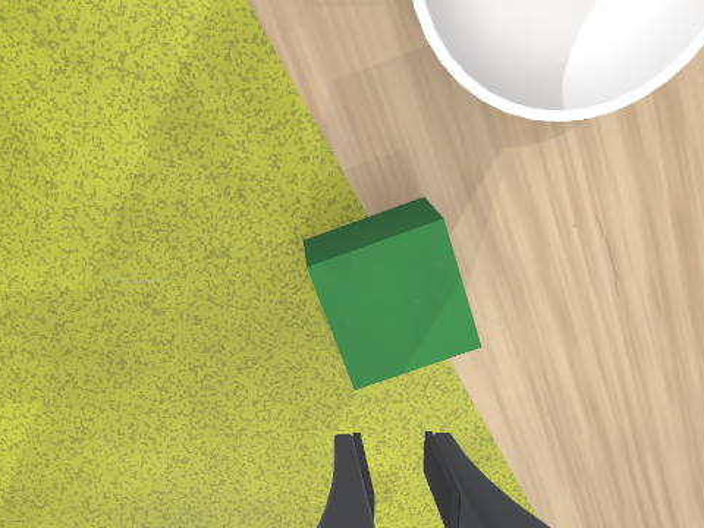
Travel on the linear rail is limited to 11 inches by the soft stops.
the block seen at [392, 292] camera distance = 7.6 inches
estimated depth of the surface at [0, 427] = 8.8 inches
